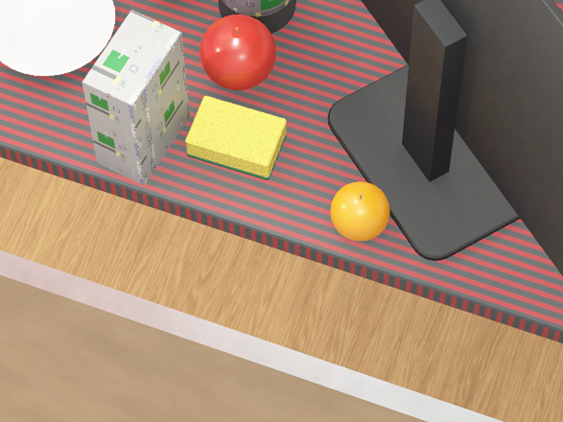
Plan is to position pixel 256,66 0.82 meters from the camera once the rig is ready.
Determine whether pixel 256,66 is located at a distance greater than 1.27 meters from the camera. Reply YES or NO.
YES
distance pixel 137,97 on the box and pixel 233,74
0.18 meters
